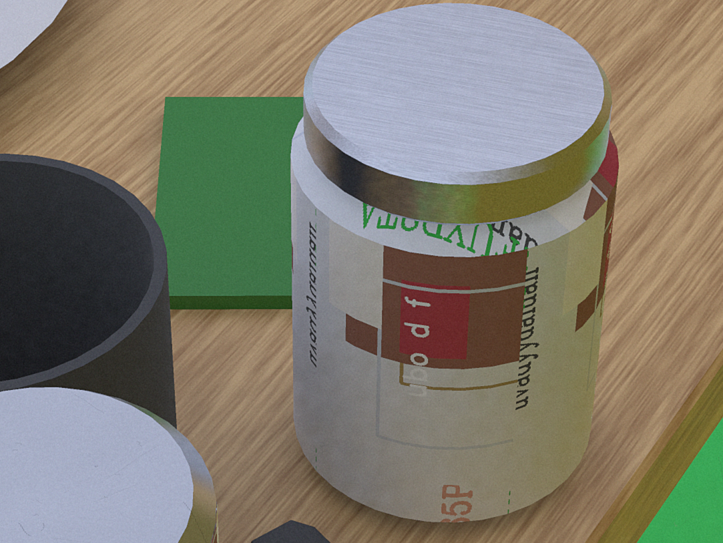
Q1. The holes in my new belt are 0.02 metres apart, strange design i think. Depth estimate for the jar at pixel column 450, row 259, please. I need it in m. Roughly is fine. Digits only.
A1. 0.5

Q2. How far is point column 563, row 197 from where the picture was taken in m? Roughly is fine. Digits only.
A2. 0.51

